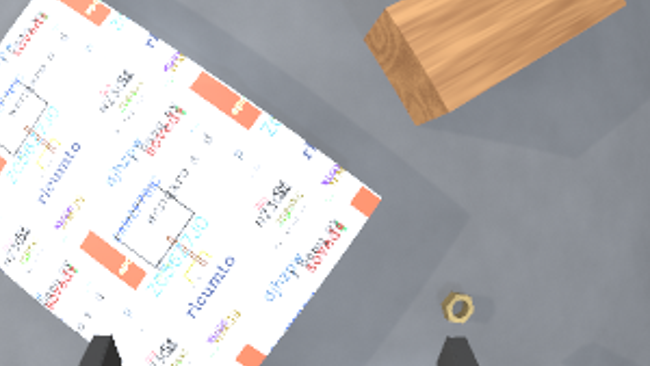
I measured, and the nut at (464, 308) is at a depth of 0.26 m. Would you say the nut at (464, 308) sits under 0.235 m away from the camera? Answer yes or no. no
